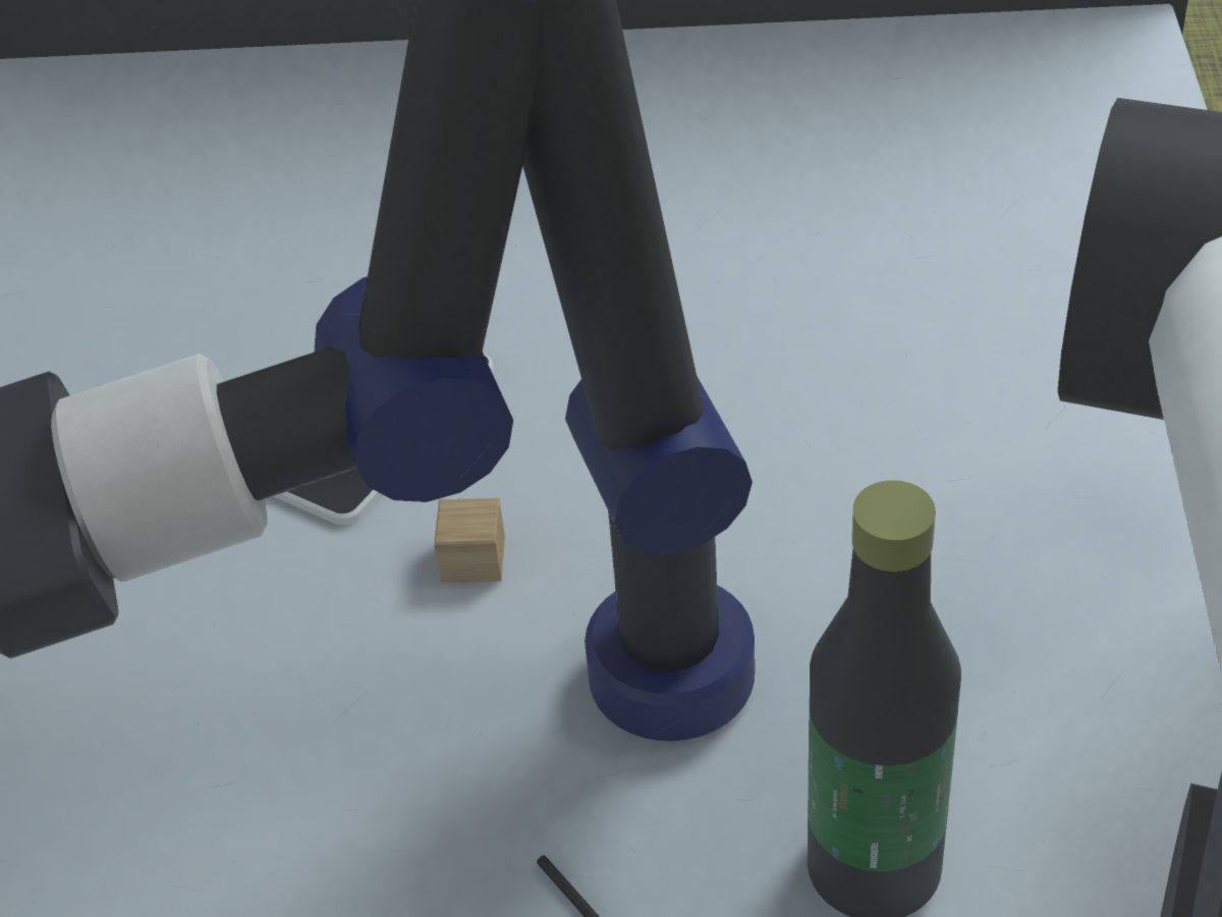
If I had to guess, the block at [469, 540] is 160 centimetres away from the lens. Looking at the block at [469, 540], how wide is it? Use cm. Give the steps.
Distance from the camera ≈ 100.5 cm
Opposite edges: (435, 540), (504, 540)
Size in the image = 504 − 435 = 69 px
Focal length ≈ 1990 px
Actual size = distance from the camera × size in the image / focal length = 100.5 × 69 / 1990 = 3.5 cm
